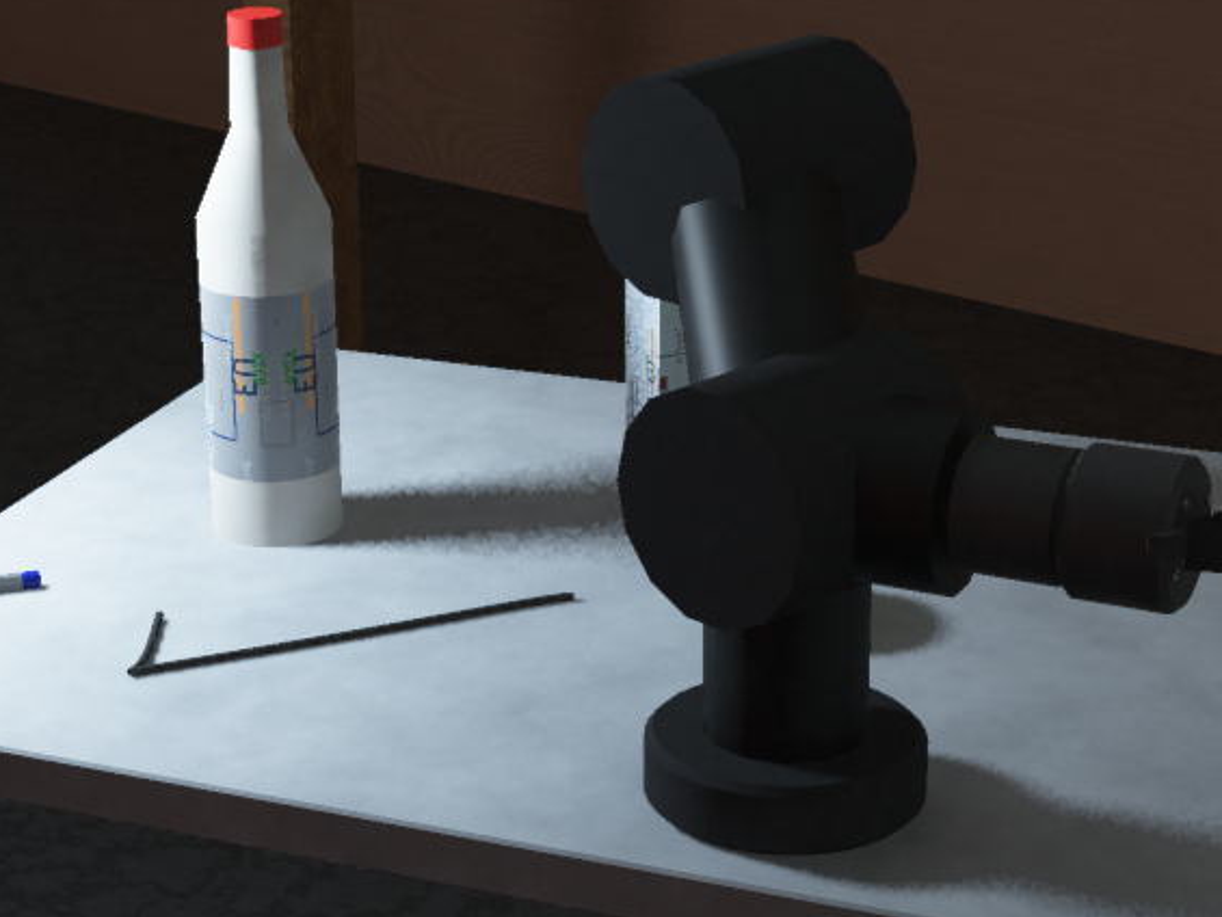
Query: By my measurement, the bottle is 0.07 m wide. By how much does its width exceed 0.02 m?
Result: 0.05 m
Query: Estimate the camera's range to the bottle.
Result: Approximately 1.63 m
